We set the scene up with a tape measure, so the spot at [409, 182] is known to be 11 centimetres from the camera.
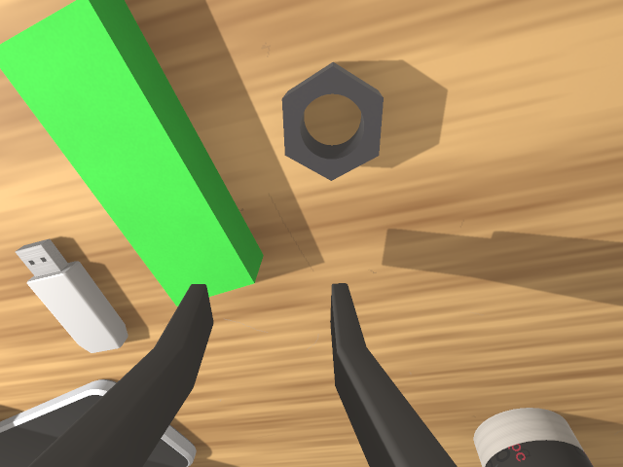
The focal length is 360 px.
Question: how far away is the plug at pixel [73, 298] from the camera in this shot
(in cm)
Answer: 13.1 centimetres.

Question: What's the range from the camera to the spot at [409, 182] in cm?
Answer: 11 centimetres.

